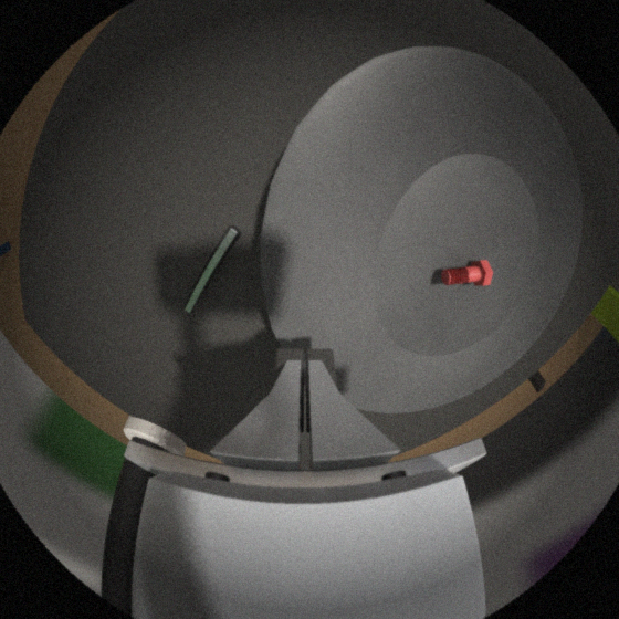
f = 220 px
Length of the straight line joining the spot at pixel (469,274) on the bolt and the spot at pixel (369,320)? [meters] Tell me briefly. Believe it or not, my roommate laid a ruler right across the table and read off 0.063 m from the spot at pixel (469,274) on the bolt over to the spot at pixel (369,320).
No need to estimate: it's 0.063 m.
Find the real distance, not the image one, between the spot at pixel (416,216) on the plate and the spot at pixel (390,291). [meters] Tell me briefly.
Straight line: 0.042 m.
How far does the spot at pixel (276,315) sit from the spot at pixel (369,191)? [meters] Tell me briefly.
0.067 m
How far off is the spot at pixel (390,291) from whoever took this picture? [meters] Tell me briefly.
0.114 m.
